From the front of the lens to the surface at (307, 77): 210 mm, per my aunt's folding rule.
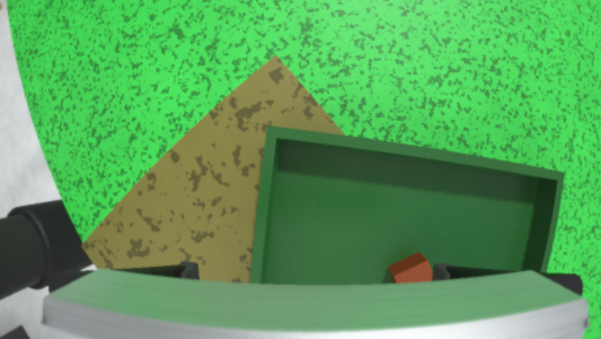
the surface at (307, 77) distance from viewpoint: 210 mm.
